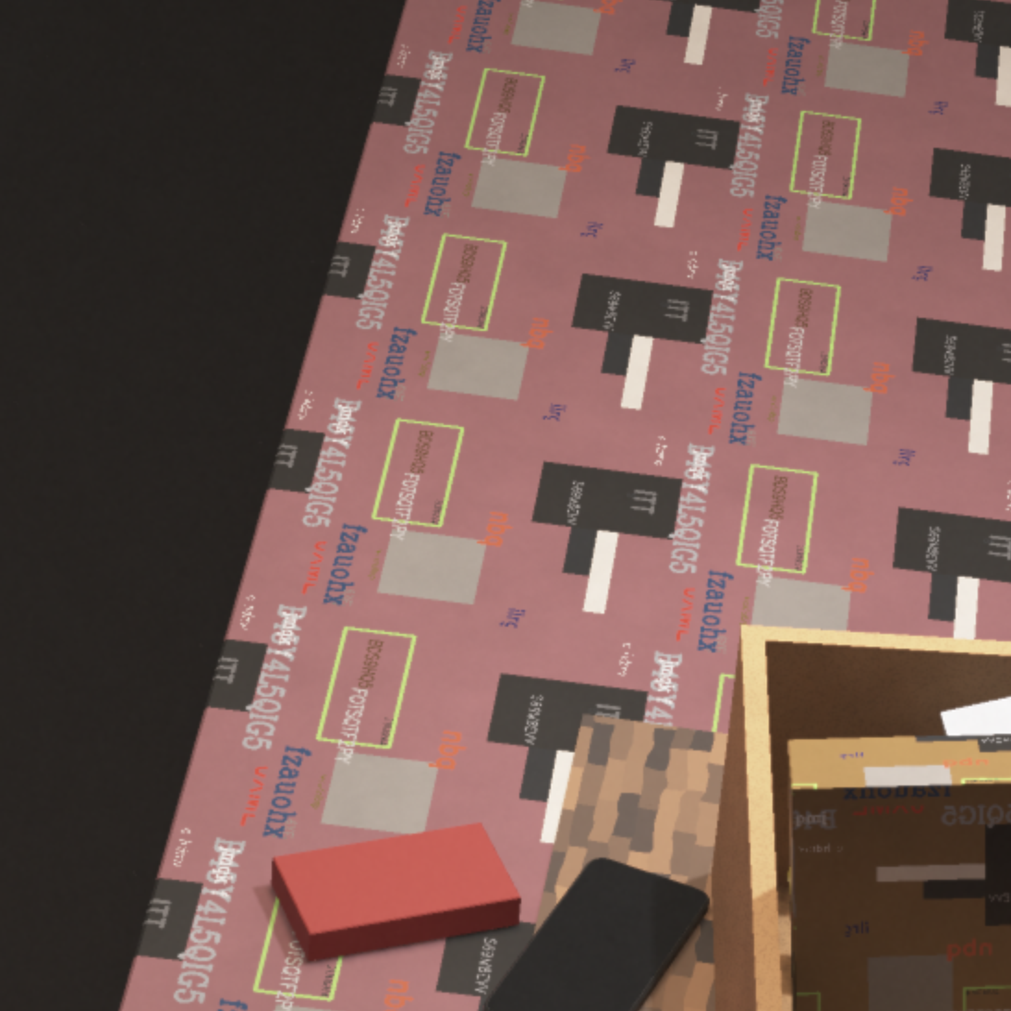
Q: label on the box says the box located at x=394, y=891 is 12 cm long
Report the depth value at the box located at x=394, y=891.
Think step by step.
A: Real span ≈ 12.0 cm (given)
Edges: (284, 910), (504, 871)
Apparent span = √((504 - 284)² + (910 - 871)²) = 223 px
Focal length ≈ 4880 px
Distance = focal length · real span / apparent span = 4880 · 12.0 / 223 = 262.6 cm
